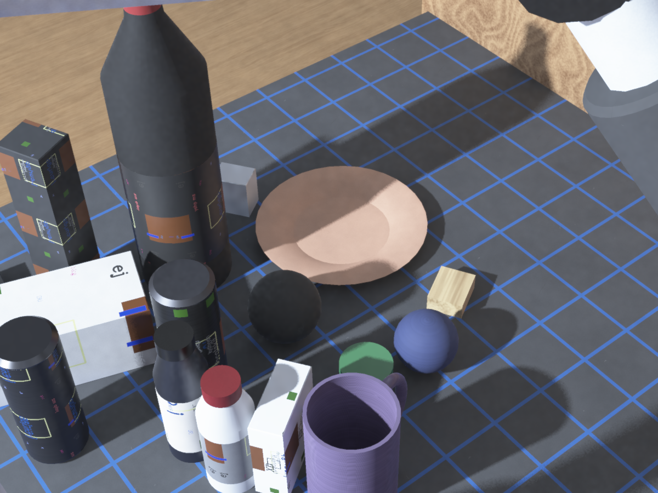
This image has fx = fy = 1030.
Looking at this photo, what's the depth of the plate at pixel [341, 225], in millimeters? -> around 1047 millimeters
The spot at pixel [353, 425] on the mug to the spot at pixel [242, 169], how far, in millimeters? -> around 332 millimeters
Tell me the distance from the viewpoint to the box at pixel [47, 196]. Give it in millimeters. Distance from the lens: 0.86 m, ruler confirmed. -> 860 millimeters
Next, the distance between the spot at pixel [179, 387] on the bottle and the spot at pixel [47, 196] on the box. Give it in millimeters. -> around 206 millimeters
